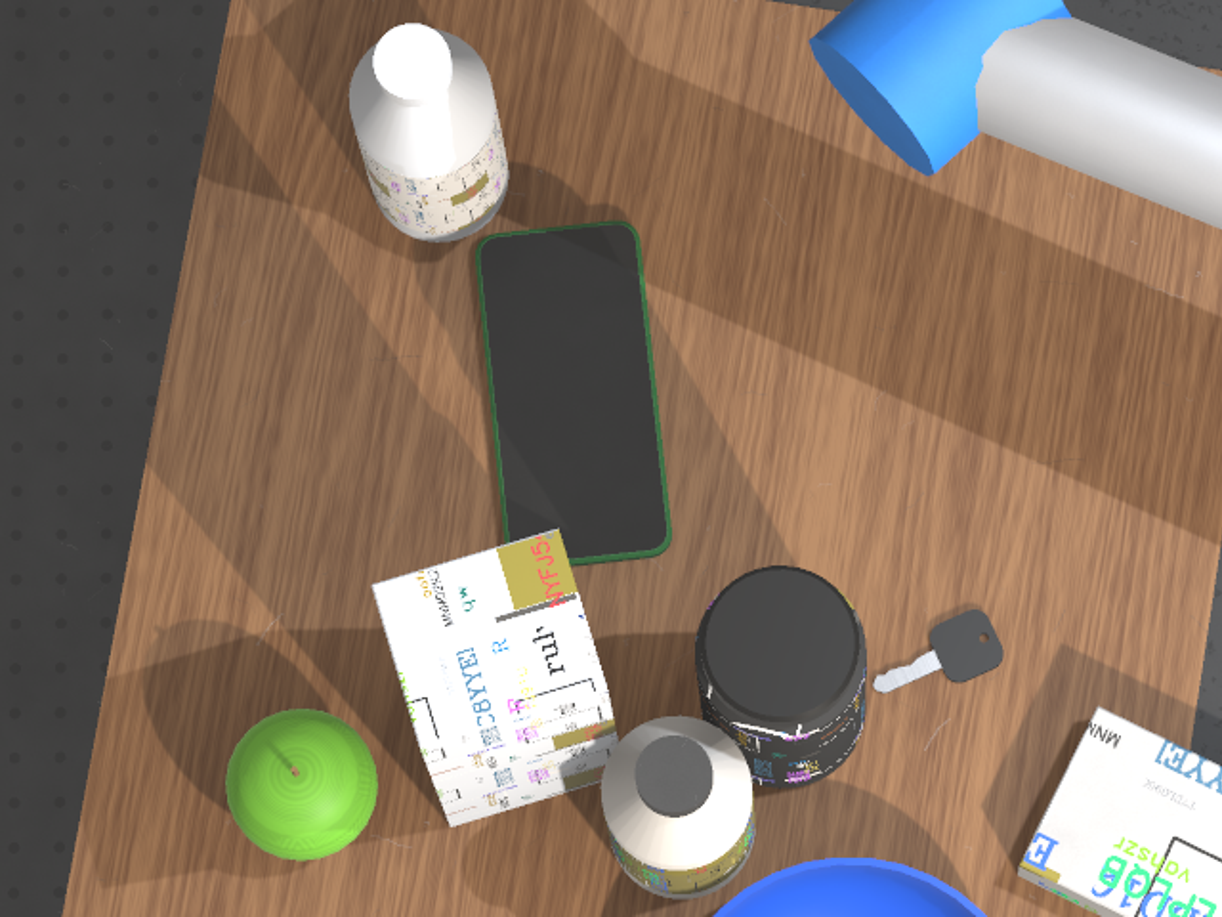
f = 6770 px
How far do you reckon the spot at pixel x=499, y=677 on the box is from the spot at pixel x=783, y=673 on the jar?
Approx. 0.12 meters.
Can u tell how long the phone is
Approx. 0.14 meters.
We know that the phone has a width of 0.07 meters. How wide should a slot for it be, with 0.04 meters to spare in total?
0.11 meters.
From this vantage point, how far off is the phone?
Approx. 2.89 meters.
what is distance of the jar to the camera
Approx. 2.71 meters.
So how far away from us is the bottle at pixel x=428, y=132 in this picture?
Approx. 2.76 meters.
